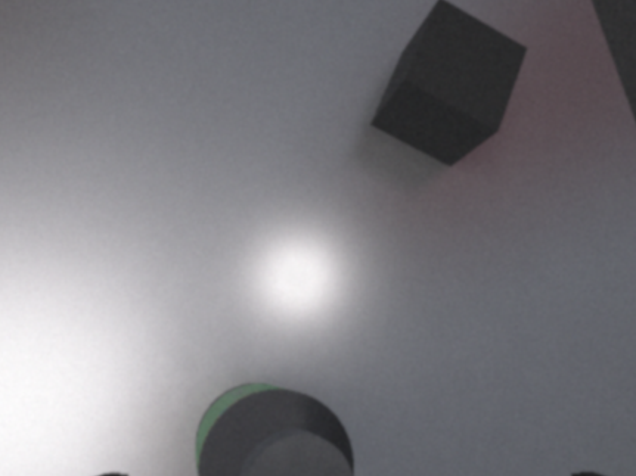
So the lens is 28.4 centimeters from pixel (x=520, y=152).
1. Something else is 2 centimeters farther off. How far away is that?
That comes to 30.4 centimeters.
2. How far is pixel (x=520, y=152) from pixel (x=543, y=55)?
6.3 centimeters
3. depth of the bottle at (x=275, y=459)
13 centimeters.
